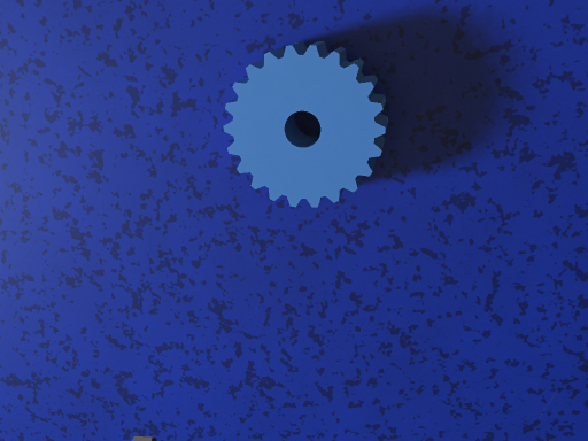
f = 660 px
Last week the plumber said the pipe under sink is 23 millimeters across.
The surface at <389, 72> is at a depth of 230 millimeters.
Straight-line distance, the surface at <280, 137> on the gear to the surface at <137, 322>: 112 millimeters.
